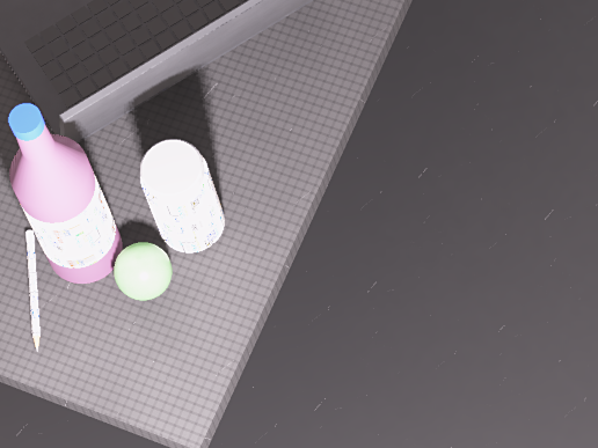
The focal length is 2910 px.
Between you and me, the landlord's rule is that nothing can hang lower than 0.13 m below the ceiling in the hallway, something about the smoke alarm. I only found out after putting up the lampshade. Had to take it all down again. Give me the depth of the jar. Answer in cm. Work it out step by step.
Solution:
Actual size: about 6.3 cm
Opposite edges: (150, 206), (212, 185)
Size in the image = sqrt((212 - 150)^2 + (206 - 185)^2) = 65 px
Depth = focal length * actual size / size in the image = 2910 * 6.3 / 65 = 282.0 cm
